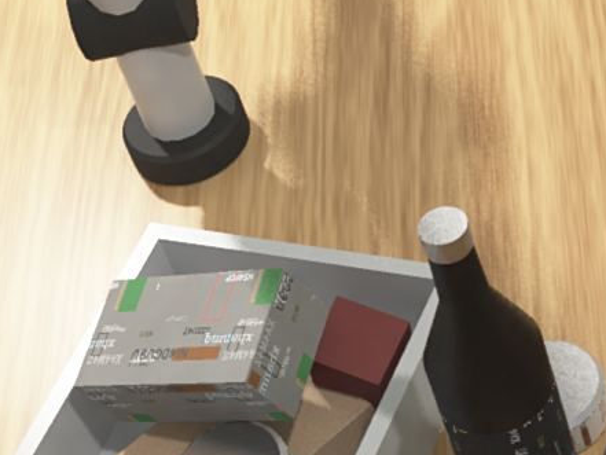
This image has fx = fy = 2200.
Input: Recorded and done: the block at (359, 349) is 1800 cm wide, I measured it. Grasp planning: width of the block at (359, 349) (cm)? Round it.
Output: I think there's been a mix-up: it looks like 6 cm, not 1800 cm.
